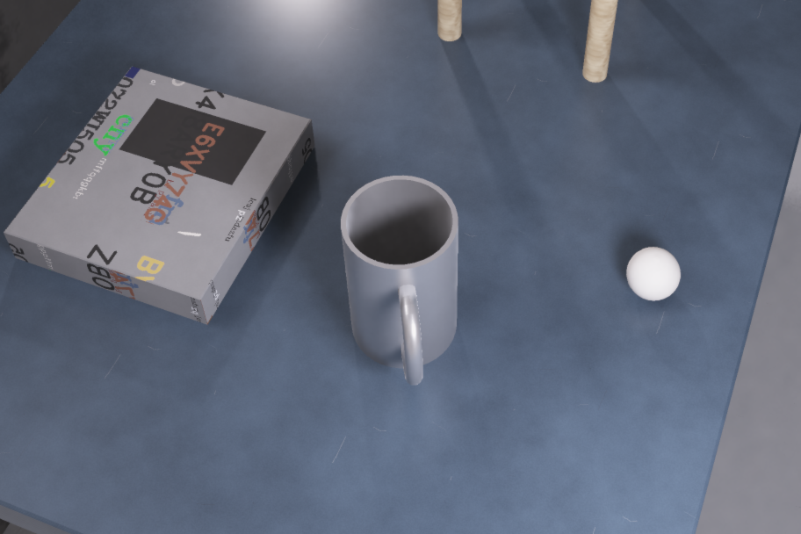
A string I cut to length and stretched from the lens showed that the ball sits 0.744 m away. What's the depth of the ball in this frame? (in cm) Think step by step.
Depth = 74.4 cm (as stated)
Answer: 74.4 cm
